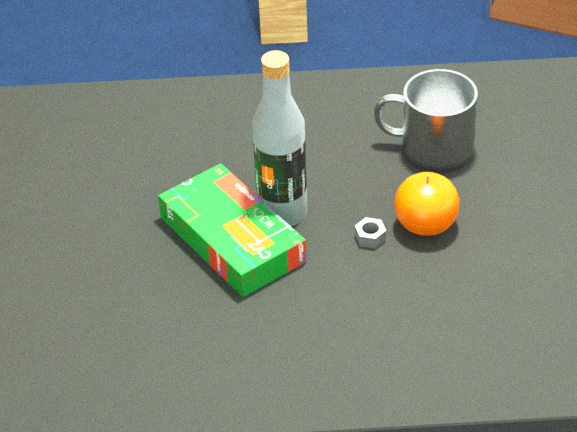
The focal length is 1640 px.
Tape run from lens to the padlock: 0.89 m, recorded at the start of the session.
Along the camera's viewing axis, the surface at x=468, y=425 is 1.73 m out.
